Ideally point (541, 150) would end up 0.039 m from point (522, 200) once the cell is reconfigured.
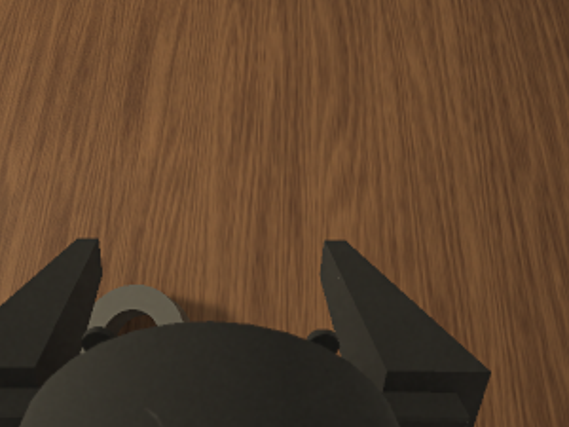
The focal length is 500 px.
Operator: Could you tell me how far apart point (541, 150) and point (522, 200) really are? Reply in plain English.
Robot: Somewhere around 0.031 m.
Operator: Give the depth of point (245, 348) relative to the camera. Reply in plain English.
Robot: Estimated at 0.065 m.
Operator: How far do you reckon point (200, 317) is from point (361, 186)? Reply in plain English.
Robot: 0.113 m
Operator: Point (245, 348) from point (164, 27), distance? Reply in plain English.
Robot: My estimate is 0.32 m.
